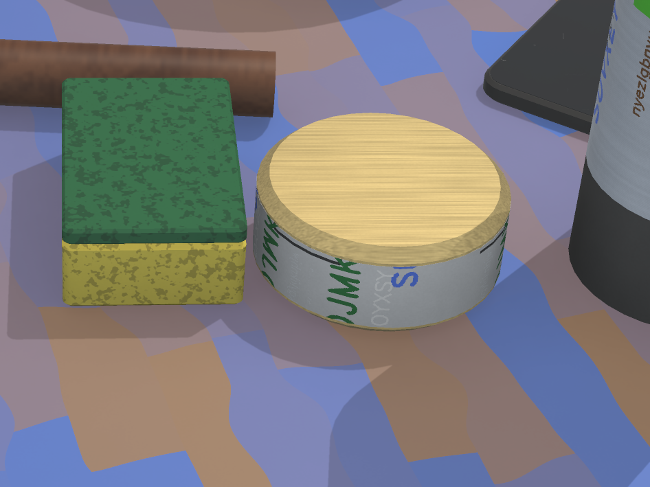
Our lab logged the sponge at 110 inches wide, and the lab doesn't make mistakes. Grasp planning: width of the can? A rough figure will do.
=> Approx. 3 inches.
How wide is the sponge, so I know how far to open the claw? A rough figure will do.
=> About 2 inches, going by the photo. Is 110 inches a typo?
